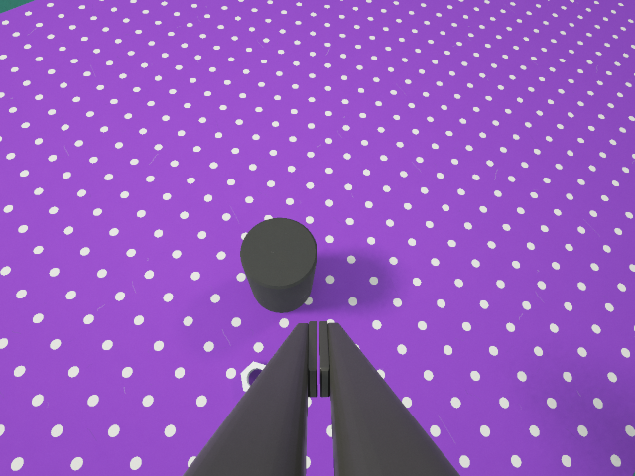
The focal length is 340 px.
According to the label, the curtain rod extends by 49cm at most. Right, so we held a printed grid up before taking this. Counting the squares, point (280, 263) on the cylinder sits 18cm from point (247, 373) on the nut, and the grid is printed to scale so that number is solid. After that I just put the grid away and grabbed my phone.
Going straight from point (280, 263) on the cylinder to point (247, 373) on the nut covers 18cm.
